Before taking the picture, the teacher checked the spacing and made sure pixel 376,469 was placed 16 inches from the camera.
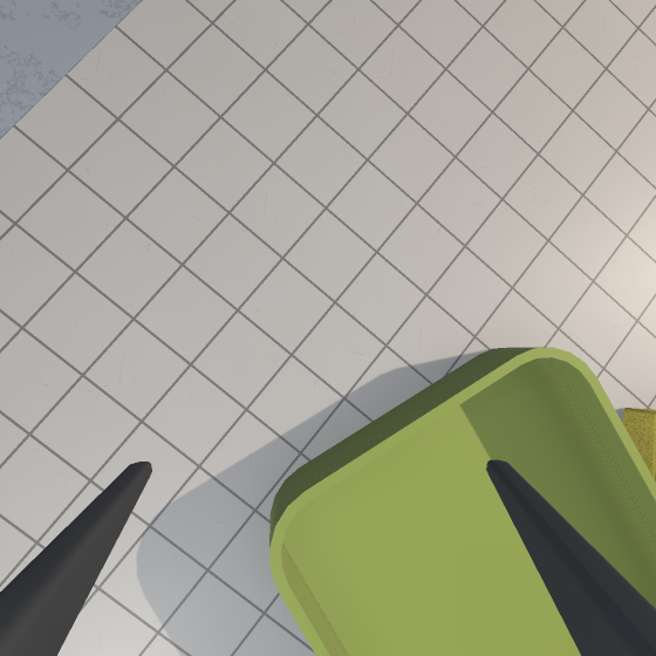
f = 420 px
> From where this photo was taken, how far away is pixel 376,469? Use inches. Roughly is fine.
16 inches.
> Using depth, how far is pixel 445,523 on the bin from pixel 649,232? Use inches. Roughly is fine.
~15 inches.
